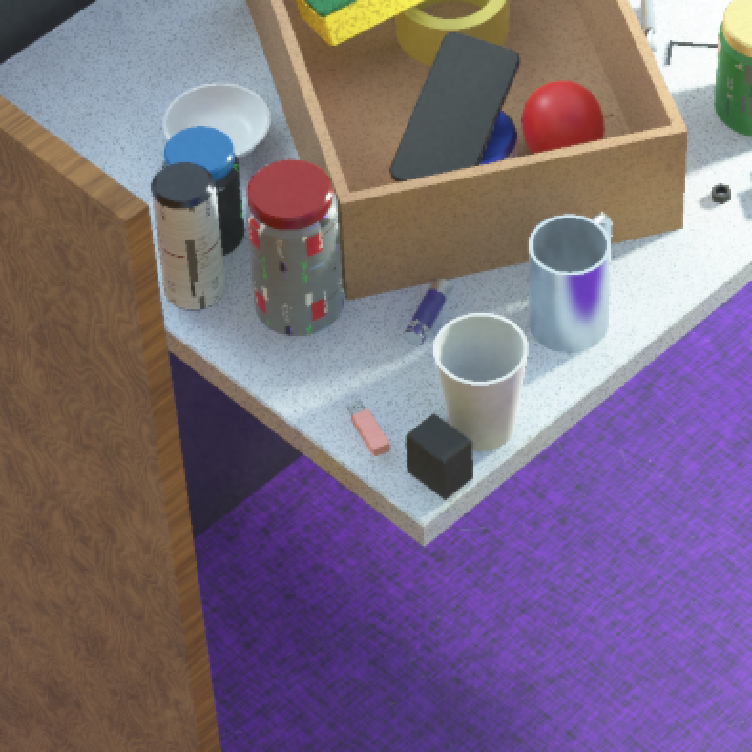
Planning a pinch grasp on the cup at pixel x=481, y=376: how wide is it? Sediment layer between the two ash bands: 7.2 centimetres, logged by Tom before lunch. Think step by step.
Distance: about 264.4 cm
Opposite edges: (439, 381), (522, 381)
Size in pixels = 522 - 439 = 83 px
Focal length: about 3310 px
Real size = distance * size in pixels / focal length = 264.4 * 83 / 3310 = 6.6 cm
